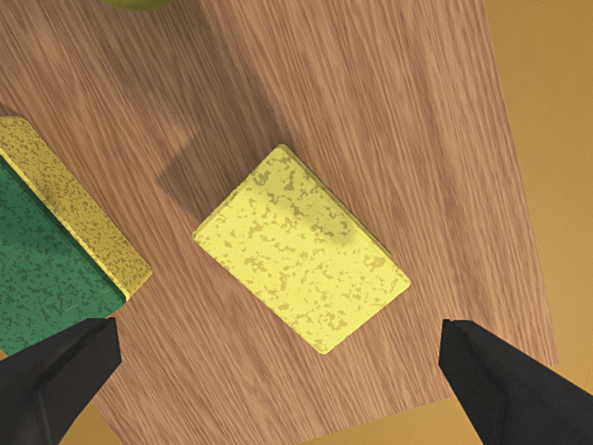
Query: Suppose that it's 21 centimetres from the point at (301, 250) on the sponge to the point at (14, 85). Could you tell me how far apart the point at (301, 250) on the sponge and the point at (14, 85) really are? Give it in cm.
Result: 21 cm
